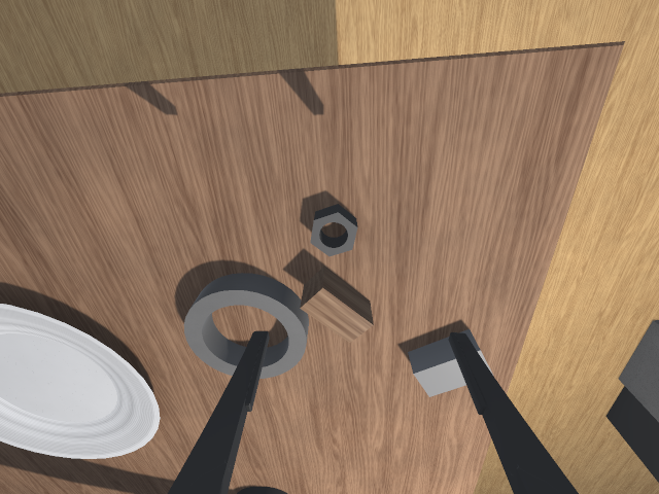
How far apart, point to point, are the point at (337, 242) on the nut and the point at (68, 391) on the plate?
Approximately 359 mm.

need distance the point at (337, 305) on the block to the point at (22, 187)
Approximately 253 mm.

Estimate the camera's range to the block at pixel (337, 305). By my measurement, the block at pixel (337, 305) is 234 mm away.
234 mm.

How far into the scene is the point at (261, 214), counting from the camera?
Approximately 232 mm.

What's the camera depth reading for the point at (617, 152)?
Approximately 785 mm.

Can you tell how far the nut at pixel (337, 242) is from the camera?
Approximately 232 mm.

